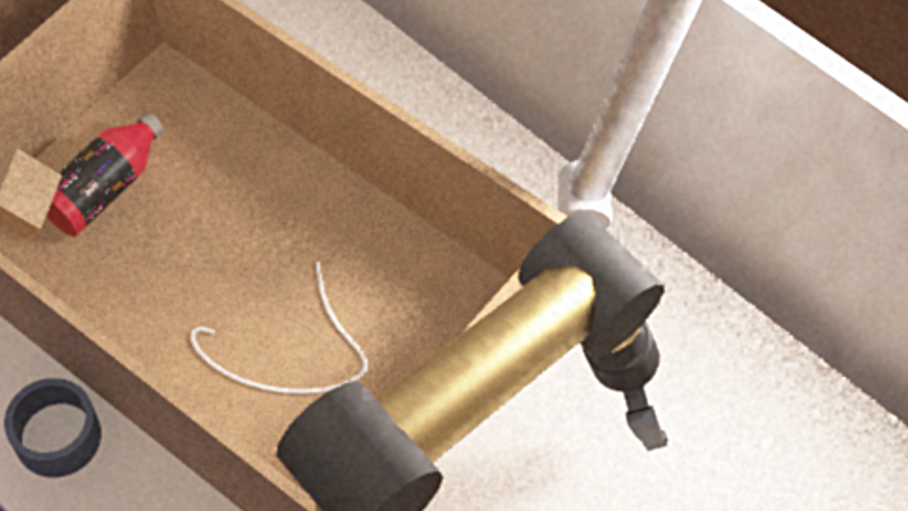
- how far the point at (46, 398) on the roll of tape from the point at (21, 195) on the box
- 0.22 m
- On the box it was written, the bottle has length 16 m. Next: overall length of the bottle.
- That 16 m doesn't fit this picture. I'd estimate 0.17 m.
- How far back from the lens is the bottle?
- 1.75 m
